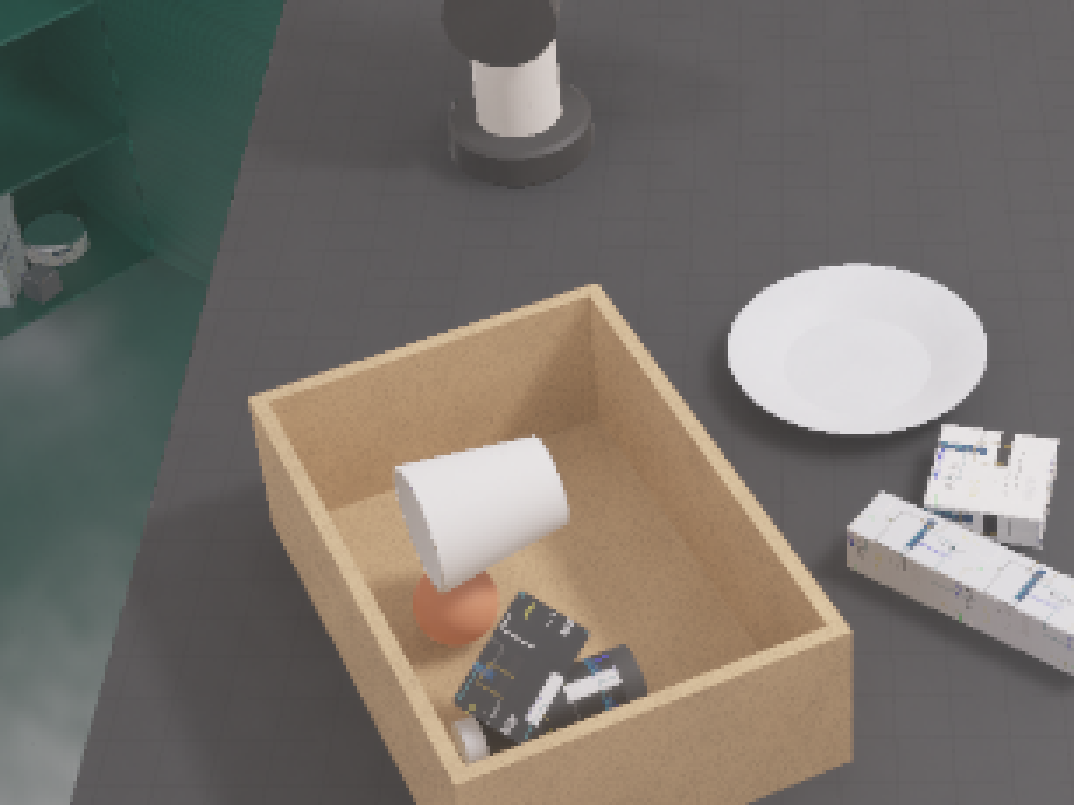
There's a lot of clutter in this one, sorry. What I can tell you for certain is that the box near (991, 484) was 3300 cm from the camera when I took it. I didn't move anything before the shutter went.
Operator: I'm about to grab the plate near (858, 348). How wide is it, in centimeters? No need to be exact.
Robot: 19 cm
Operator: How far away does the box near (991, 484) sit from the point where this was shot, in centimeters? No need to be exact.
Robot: 3300 cm can't be right. It looks like about 181 cm.
